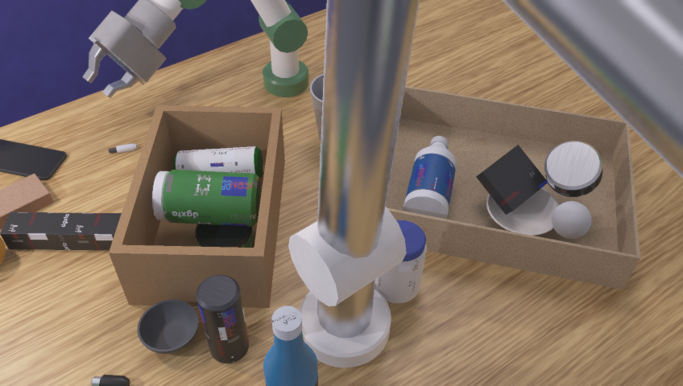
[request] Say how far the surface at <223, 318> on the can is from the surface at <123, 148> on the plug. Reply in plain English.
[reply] ~19 inches
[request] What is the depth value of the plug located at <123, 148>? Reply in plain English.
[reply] Maybe 45 inches.
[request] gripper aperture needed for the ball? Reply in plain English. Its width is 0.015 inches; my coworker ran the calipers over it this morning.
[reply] About 2 inches, going by the photo. Is 0.015 inches a typo?
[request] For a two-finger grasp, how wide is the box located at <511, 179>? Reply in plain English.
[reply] Roughly 3 inches.
